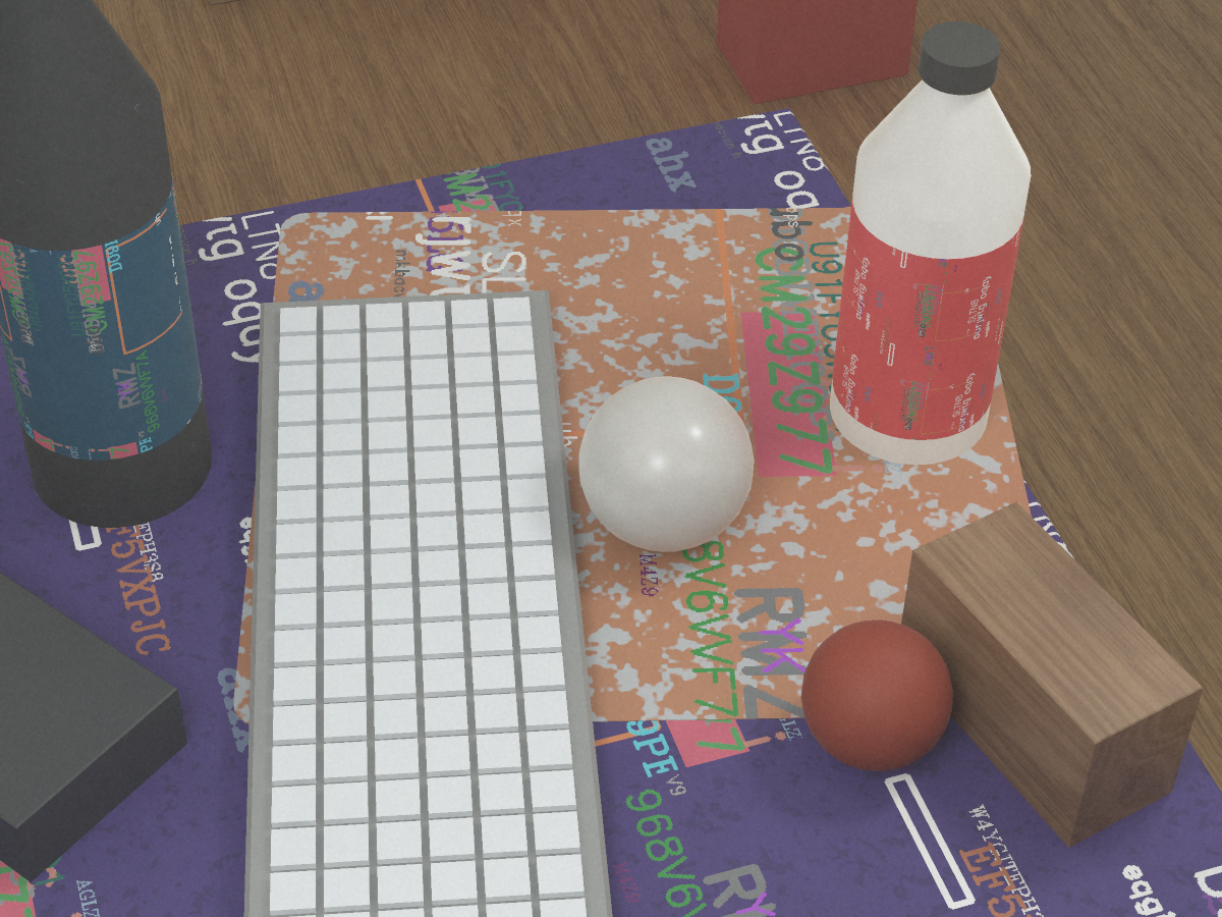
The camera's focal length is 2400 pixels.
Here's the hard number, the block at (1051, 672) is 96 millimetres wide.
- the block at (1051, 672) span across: 96 millimetres
